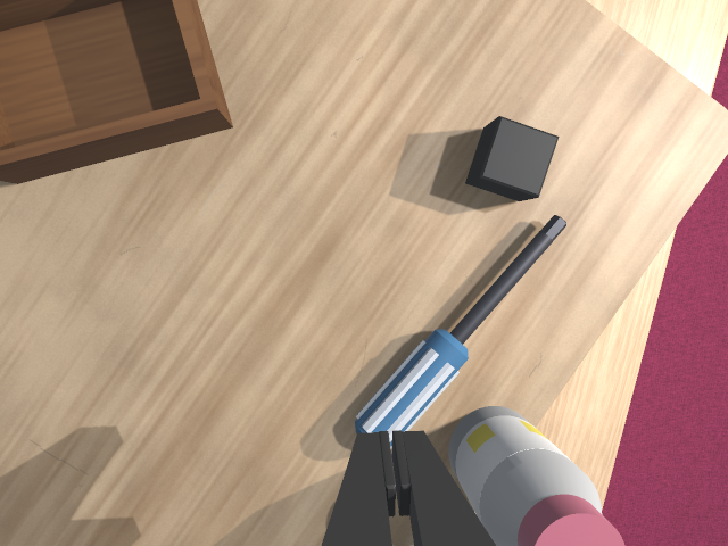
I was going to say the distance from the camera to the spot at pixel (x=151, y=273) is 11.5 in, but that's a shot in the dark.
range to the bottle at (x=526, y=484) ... 7.6 in.
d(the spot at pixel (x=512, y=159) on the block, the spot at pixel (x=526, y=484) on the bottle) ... 4.9 in.
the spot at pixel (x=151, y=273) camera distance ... 9.8 in.
